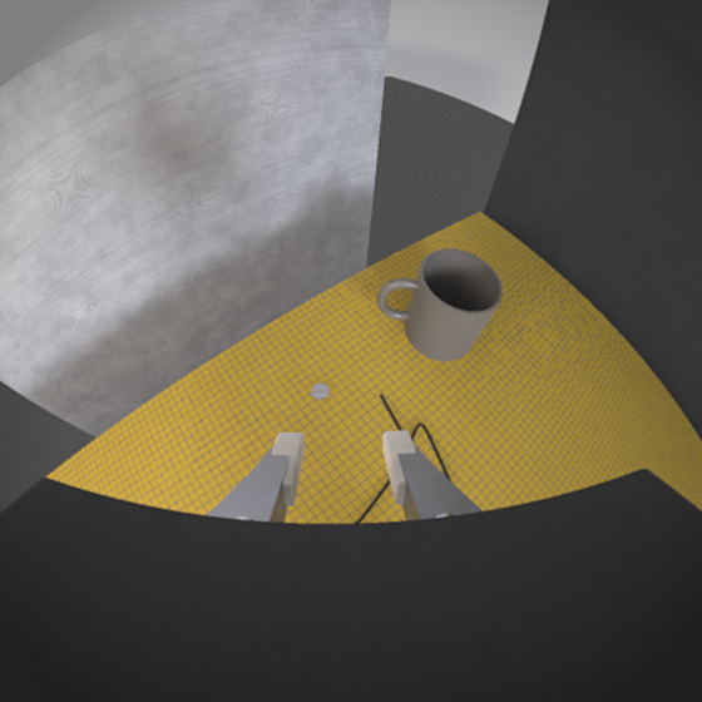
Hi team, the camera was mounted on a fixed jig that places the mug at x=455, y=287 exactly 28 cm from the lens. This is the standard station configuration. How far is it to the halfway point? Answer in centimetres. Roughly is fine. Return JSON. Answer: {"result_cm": 14}
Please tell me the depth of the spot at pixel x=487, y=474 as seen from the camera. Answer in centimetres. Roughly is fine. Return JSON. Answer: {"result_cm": 22}
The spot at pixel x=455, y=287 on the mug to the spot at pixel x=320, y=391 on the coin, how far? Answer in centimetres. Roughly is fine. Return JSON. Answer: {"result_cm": 15}
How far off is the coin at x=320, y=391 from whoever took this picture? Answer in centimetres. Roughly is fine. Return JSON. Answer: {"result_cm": 25}
